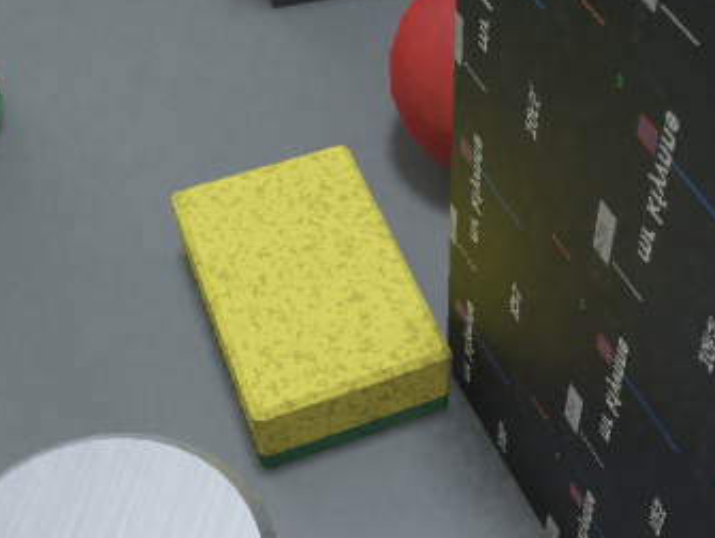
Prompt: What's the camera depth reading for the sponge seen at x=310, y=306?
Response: Approximately 13.5 in.

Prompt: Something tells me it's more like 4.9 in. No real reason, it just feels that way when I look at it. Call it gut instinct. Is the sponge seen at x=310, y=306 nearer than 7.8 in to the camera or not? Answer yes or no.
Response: No.

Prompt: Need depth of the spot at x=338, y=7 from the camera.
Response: Approximately 18.3 in.

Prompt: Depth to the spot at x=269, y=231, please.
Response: Approximately 14.2 in.

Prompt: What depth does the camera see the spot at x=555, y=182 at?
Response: Approximately 9.5 in.

